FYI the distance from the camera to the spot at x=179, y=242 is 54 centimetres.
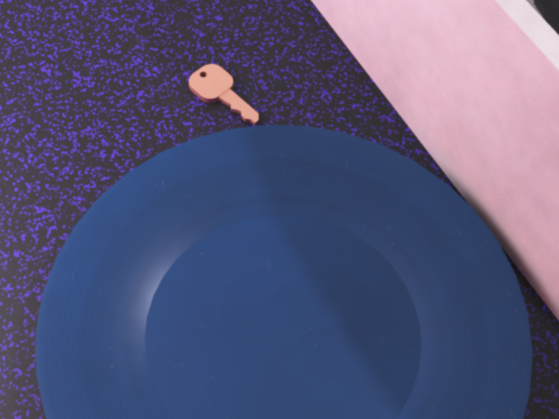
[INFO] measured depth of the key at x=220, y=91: 60.1 centimetres.
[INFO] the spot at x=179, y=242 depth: 54 centimetres.
